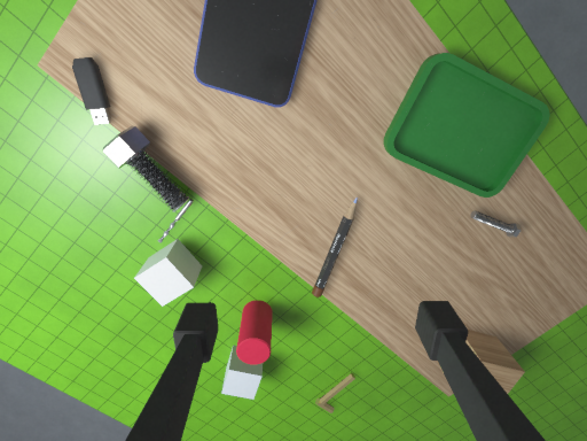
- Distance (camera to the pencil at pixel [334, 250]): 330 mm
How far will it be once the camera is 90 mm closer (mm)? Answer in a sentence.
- Going by the figure you gave, it's 240 mm.
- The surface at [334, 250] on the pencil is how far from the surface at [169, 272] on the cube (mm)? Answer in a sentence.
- I get 152 mm.
